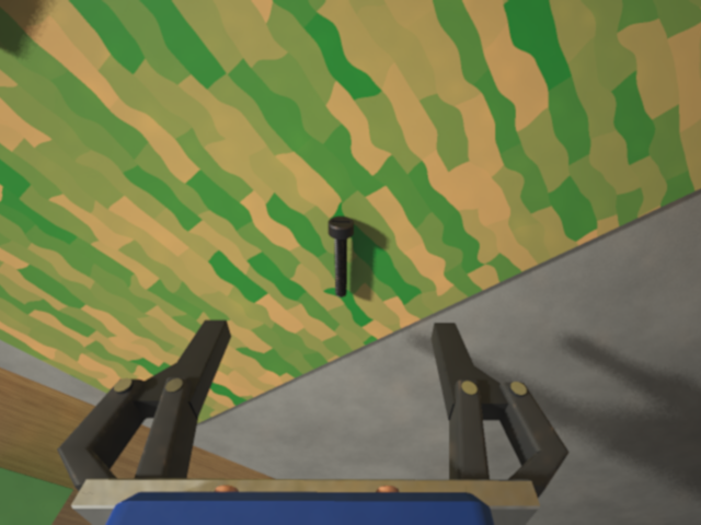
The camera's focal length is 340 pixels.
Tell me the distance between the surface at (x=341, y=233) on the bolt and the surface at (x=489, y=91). About 7.7 cm apart.
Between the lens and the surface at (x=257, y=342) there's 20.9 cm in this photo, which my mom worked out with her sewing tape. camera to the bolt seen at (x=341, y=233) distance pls Depth: 14.6 cm.
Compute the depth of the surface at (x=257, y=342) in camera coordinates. 20.9 cm.
